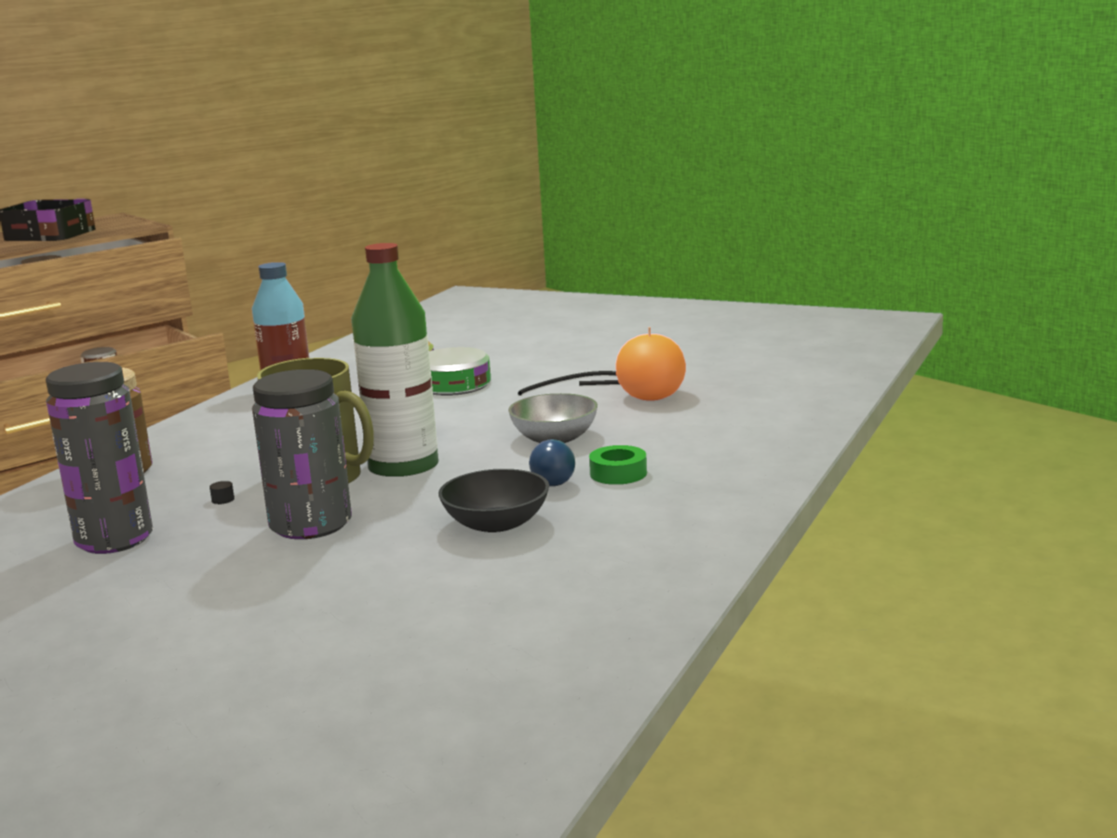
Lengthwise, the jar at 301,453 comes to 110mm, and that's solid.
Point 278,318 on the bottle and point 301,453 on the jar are 312mm apart.
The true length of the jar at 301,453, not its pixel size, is 110mm.
